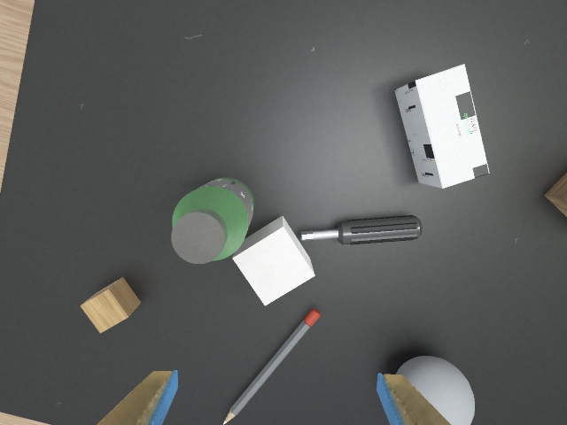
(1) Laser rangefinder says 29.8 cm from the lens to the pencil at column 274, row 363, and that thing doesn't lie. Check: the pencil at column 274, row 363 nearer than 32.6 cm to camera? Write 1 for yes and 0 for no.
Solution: 1
